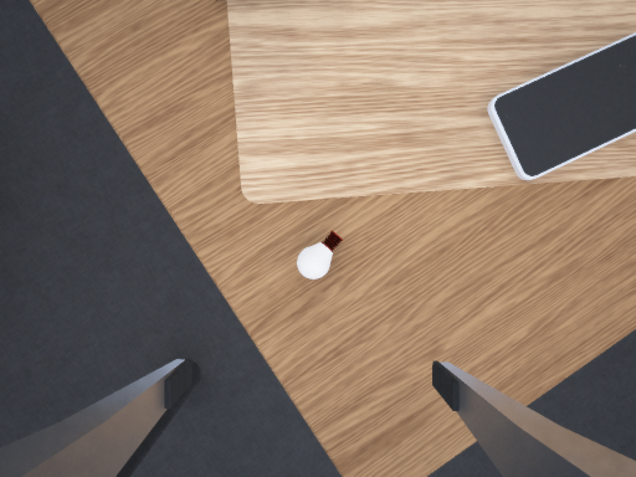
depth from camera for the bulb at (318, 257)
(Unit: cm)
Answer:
Around 26.1 cm.
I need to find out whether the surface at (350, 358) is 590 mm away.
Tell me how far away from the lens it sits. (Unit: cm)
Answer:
Around 28.4 cm.
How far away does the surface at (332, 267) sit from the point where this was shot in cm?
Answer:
Around 28.5 cm.
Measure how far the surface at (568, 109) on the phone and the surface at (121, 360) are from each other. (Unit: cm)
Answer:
Around 117.5 cm.
